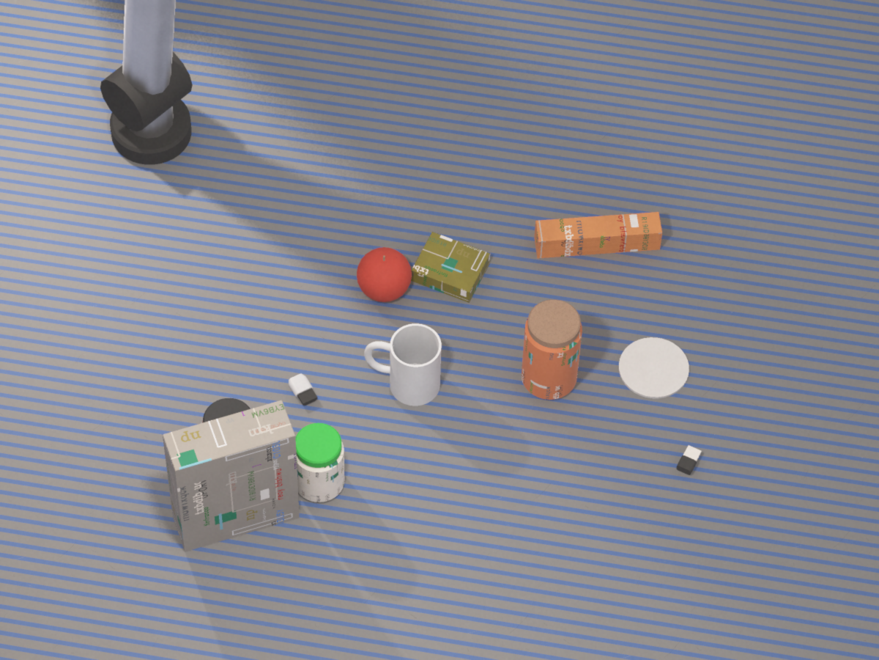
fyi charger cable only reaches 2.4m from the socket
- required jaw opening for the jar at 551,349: 0.08m
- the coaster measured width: 0.1m
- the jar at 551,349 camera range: 3.79m
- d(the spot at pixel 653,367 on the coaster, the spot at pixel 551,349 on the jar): 0.2m
